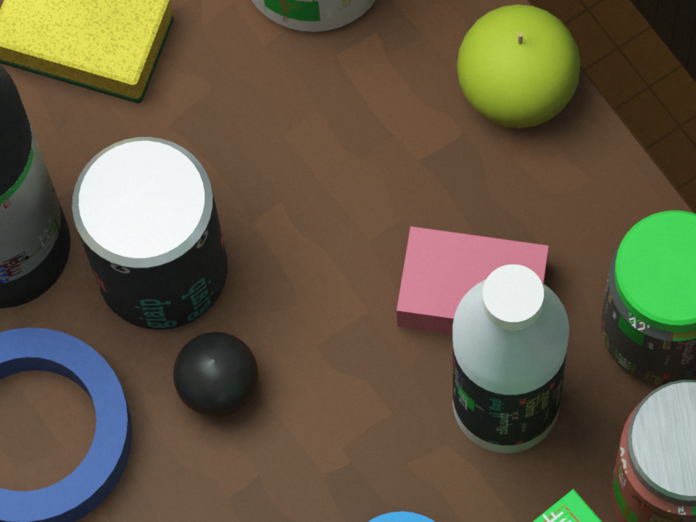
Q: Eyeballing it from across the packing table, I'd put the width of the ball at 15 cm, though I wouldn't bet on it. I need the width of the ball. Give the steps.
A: Depth ≈ 146.1 cm
Edges: (185, 344), (245, 404)
Size in pixels = √((245 − 185)² + (404 − 344)²) = 85 px
Focal length ≈ 2700 px
Actual size = depth × size in pixels ÷ focal length = 146.1 × 85 ÷ 2700 = 4.6 cm
